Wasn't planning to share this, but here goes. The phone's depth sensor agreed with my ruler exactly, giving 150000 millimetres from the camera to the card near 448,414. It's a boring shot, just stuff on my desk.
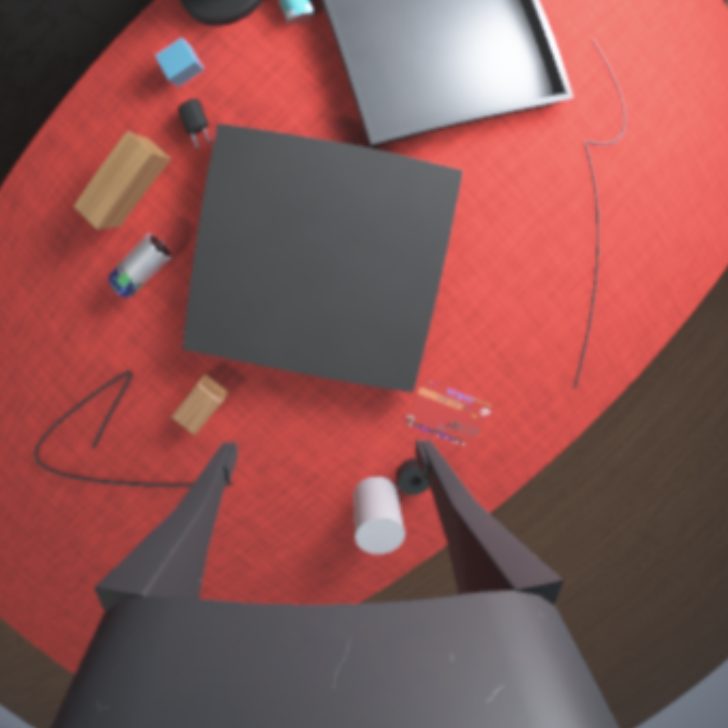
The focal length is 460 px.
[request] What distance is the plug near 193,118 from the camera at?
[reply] 360 millimetres
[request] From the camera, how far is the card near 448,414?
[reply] It looks closer to 491 millimetres, so I'd double-check that 150000 millimetres.
